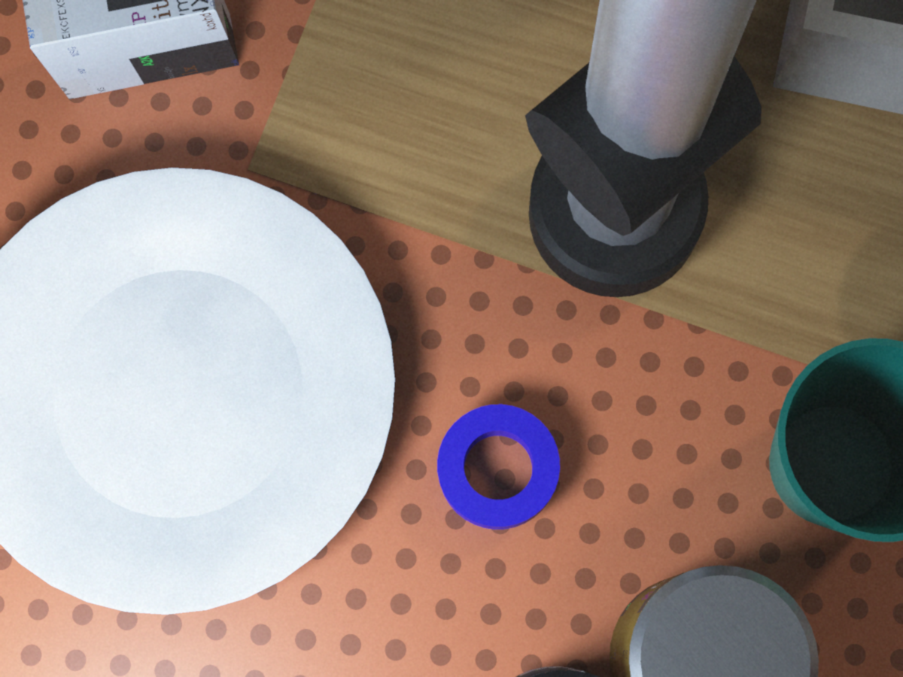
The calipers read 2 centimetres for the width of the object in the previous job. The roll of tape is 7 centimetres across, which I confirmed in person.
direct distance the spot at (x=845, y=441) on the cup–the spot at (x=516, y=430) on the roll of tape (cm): 19
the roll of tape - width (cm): 7
